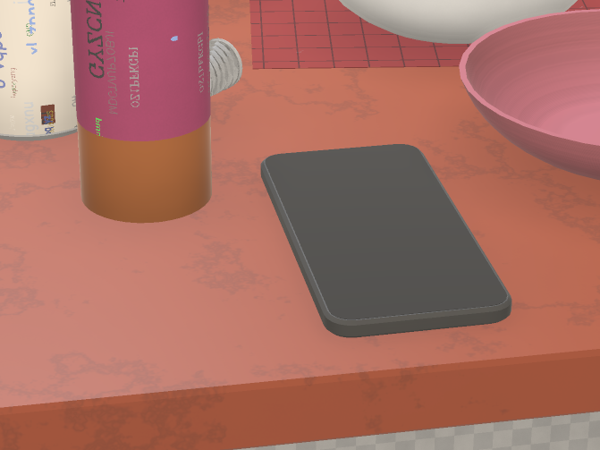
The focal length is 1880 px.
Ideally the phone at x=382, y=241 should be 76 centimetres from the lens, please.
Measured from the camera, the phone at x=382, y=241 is 80.2 centimetres away.
